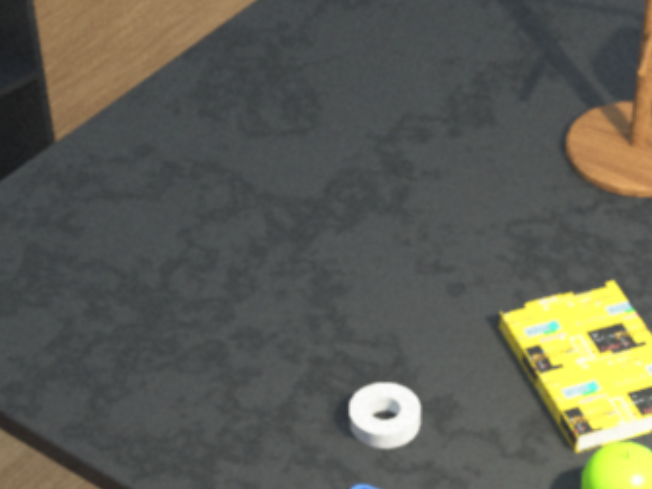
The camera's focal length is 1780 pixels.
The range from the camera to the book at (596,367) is 1.7 metres.
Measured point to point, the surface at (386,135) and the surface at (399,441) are 0.47 metres apart.
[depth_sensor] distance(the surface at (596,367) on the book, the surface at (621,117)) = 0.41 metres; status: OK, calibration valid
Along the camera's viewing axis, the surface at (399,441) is 1.64 metres out.
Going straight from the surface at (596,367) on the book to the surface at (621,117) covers 0.41 metres.
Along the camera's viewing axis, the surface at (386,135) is 2 metres out.
